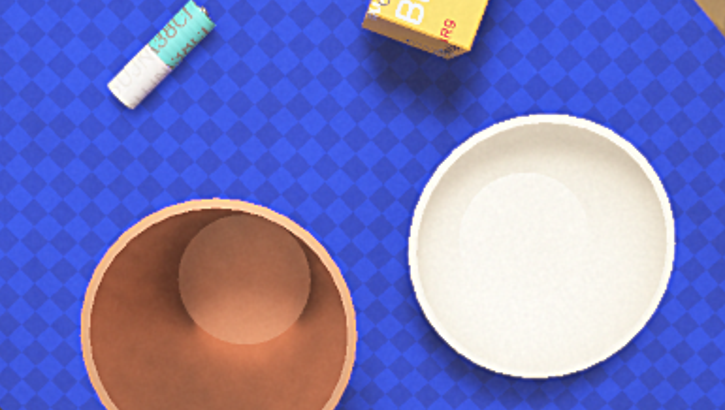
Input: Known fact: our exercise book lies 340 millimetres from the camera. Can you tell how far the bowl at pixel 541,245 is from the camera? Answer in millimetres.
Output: 419 millimetres
